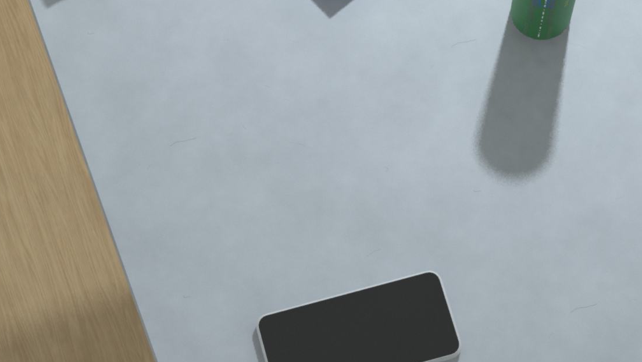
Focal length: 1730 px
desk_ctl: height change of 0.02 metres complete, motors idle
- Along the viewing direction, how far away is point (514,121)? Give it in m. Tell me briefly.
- 1.47 metres from the camera.
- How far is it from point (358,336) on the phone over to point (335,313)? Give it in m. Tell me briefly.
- Just about 0.03 metres.
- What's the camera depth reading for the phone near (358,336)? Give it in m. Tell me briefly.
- About 1.39 metres from the camera.
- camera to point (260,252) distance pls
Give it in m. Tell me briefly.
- It's roughly 1.43 metres from the lens.
